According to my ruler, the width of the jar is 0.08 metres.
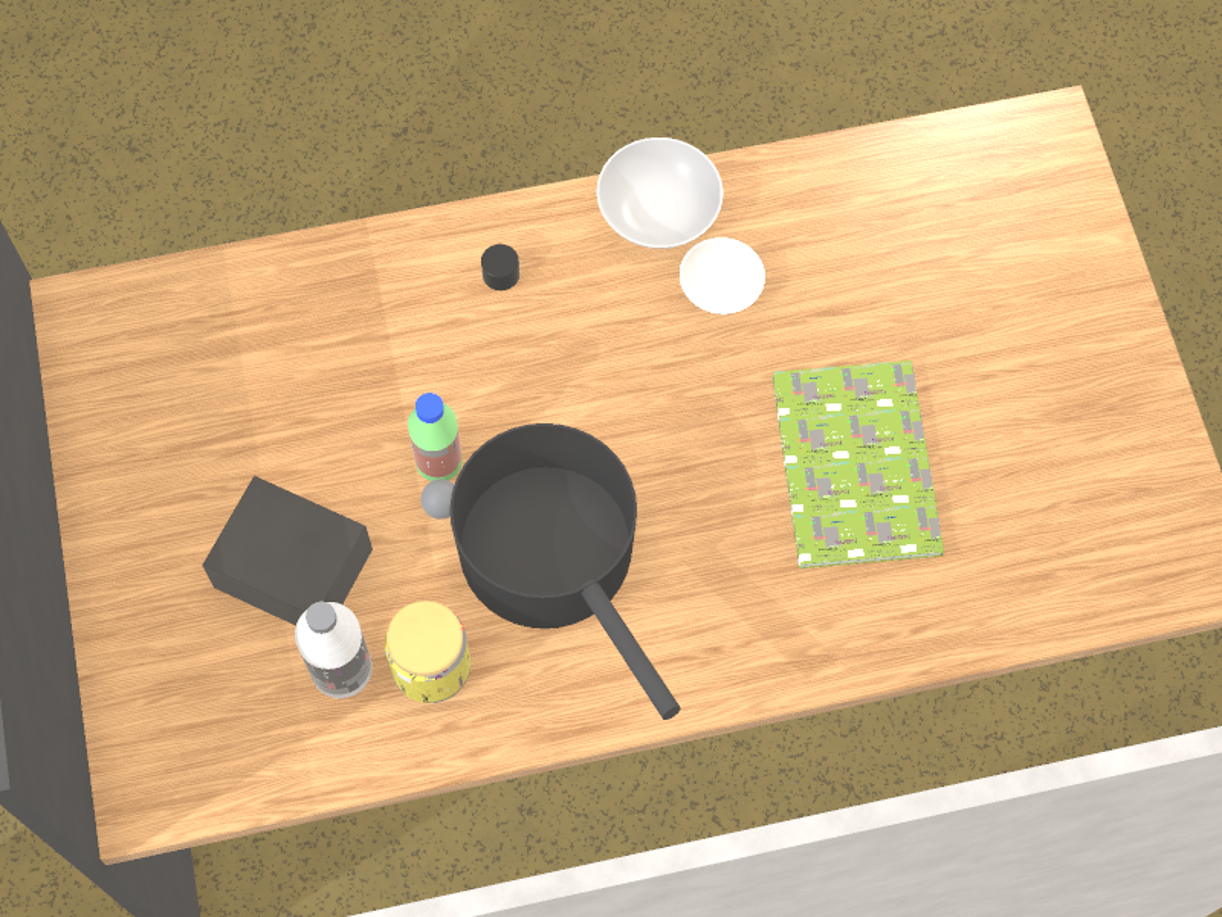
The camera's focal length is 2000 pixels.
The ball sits 2.16 metres from the camera.
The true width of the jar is 0.08 metres.
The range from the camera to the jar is 2.03 metres.
